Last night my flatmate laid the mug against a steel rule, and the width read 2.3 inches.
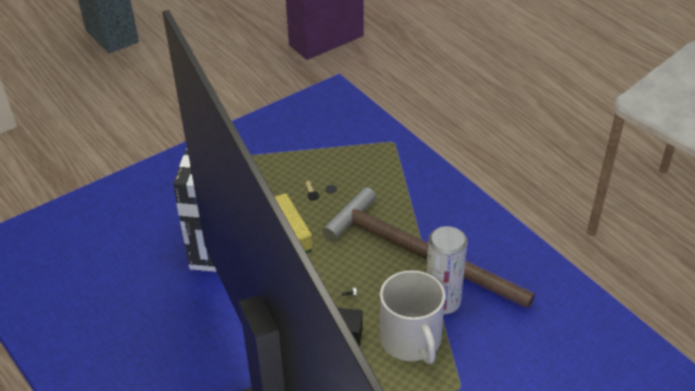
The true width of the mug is 2.3 inches.
